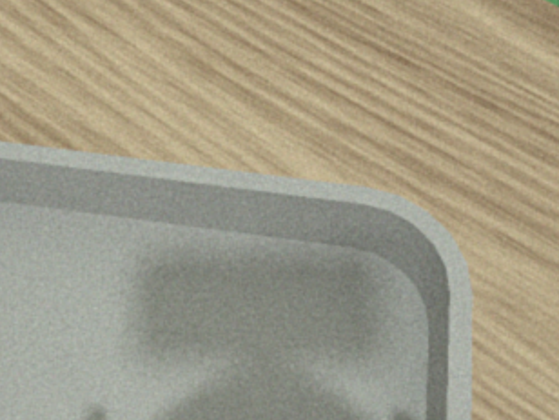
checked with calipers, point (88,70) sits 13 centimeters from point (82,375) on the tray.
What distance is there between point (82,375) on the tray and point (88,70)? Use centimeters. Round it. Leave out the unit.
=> 13
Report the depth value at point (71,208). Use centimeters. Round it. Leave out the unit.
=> 29
